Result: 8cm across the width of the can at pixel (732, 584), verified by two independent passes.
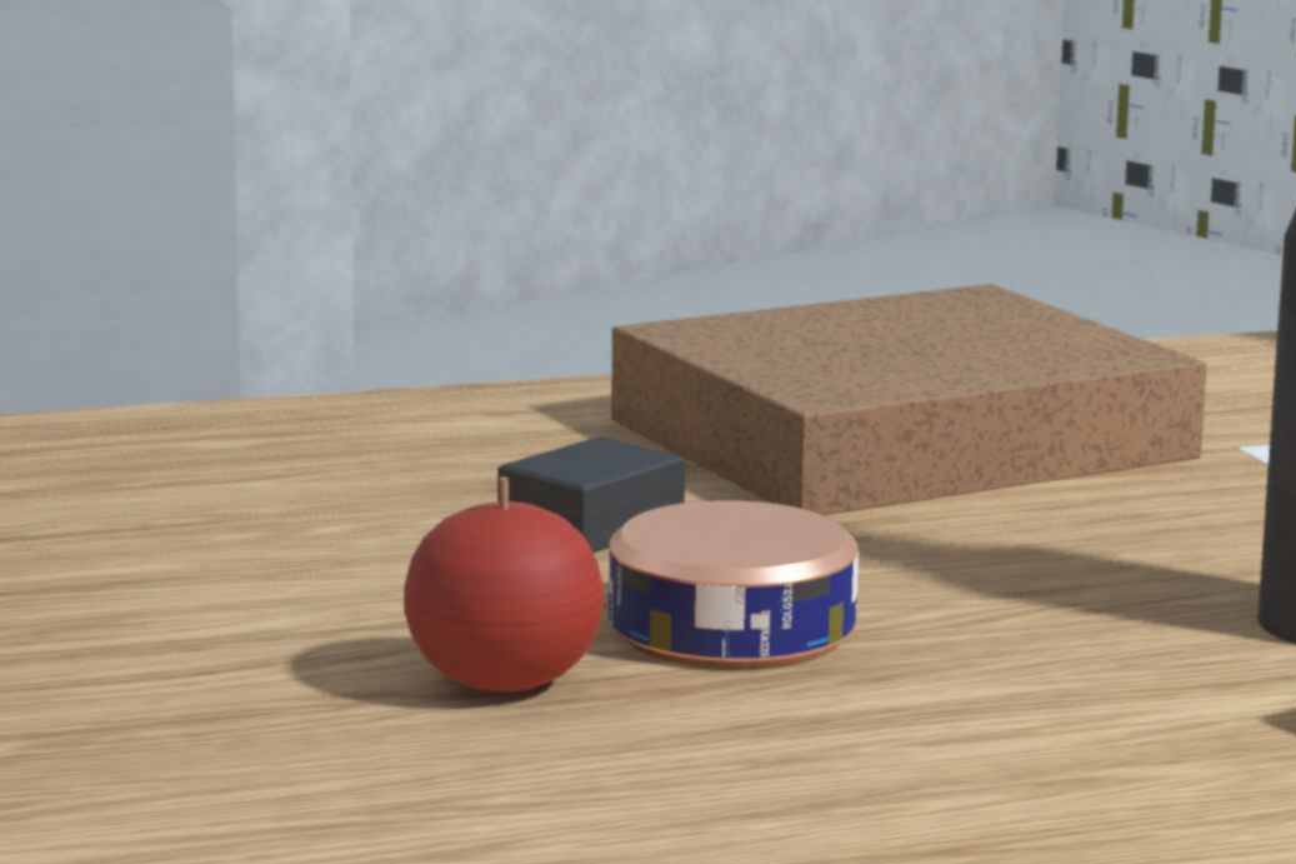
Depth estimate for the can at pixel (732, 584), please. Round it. 101cm
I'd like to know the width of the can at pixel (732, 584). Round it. 8cm
